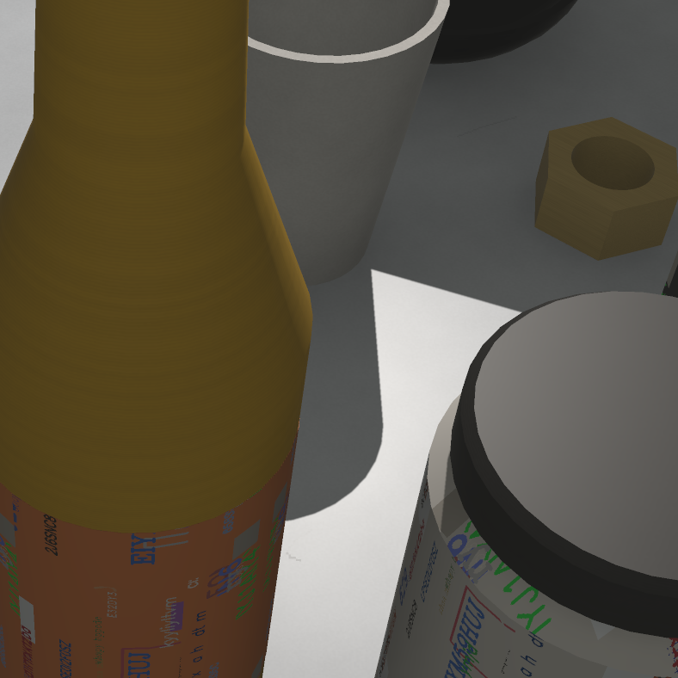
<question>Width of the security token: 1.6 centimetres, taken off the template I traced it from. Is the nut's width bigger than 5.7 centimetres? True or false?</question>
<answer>False.</answer>
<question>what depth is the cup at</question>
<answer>About 40.8 centimetres.</answer>
